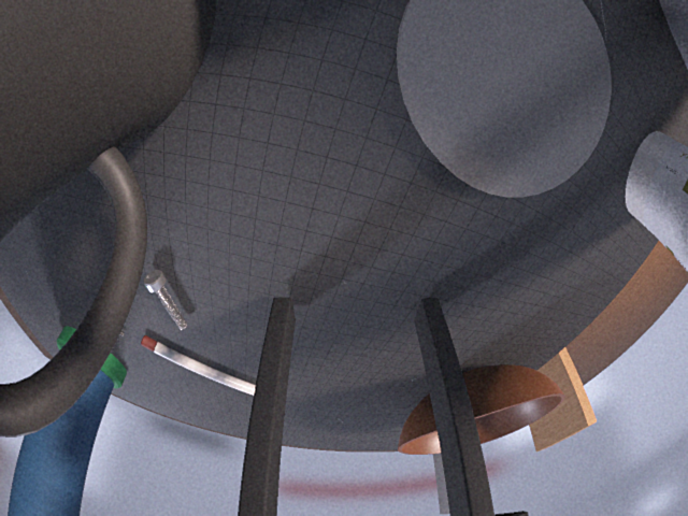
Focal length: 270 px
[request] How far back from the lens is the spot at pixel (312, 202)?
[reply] around 91 mm
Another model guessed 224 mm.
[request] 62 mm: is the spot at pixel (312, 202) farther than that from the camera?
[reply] yes
